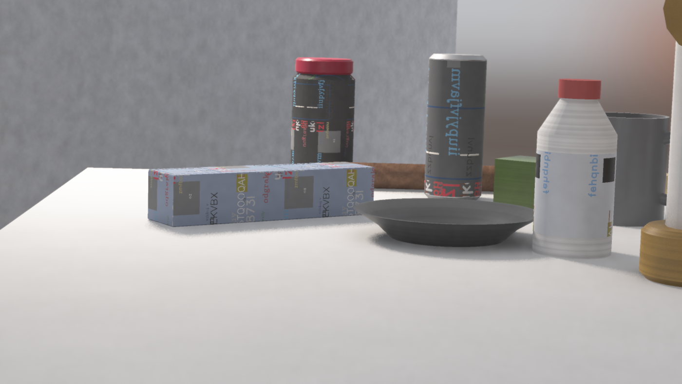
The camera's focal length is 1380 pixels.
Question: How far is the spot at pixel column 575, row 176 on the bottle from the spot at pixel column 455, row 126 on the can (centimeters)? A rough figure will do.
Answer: 30cm

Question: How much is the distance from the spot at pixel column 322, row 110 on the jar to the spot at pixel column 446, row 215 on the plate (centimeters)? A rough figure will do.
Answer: 30cm

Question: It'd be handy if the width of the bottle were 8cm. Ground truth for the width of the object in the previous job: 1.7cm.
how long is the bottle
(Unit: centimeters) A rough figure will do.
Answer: 13cm

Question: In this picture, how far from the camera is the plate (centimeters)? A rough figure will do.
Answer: 111cm

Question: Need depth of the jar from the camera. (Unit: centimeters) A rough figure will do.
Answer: 137cm

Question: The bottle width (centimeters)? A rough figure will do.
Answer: 6cm

